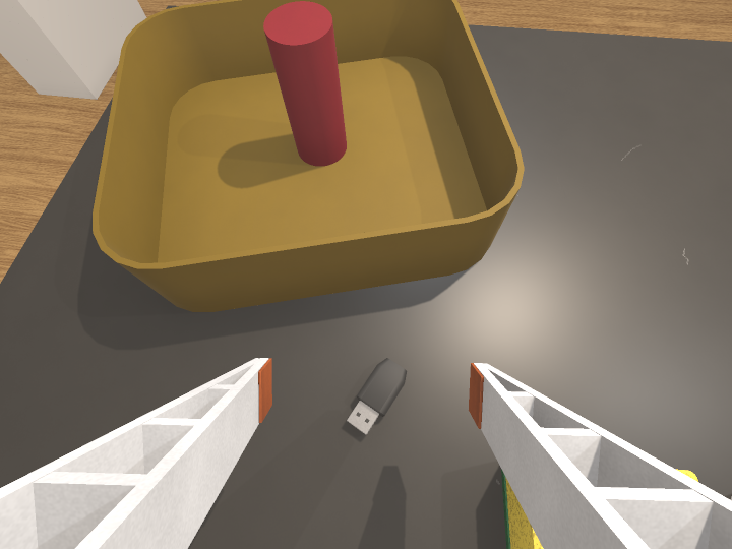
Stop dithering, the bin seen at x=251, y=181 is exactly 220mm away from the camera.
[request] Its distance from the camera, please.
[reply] 220mm
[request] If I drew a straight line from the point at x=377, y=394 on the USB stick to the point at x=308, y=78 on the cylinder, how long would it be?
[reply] roughly 139mm
